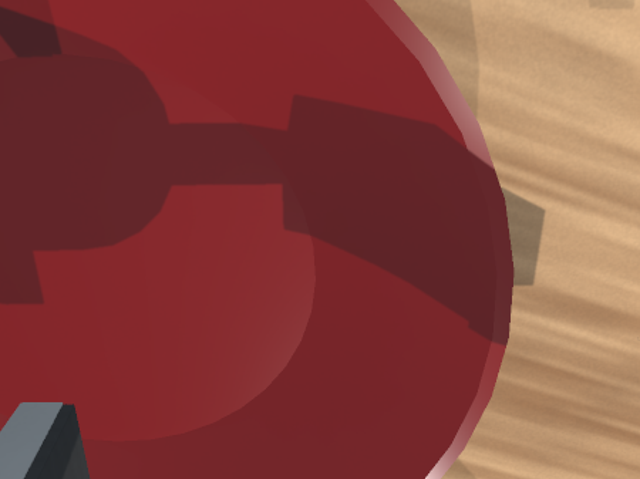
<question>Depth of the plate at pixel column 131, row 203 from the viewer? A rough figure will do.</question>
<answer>about 13 cm</answer>
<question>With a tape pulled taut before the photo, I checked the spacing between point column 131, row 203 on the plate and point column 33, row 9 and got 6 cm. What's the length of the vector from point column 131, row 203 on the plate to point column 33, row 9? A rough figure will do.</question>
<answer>6 cm</answer>
